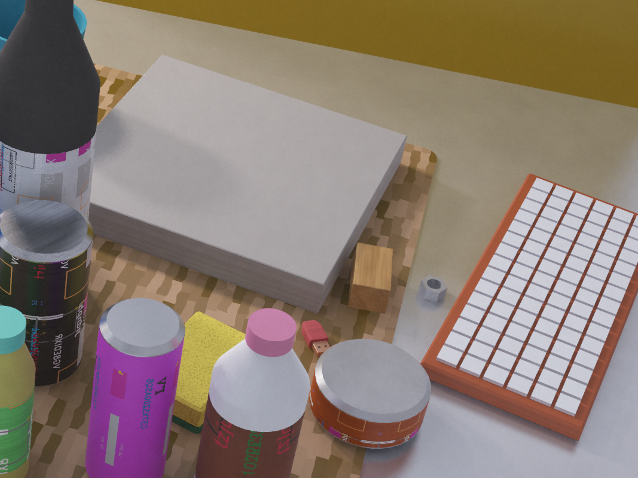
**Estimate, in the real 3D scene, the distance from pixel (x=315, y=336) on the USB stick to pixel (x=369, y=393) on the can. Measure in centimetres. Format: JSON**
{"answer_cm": 9.3}

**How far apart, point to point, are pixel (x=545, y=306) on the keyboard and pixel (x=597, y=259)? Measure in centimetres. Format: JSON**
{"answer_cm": 9}

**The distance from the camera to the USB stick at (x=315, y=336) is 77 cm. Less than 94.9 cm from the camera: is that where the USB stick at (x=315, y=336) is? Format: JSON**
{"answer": true}

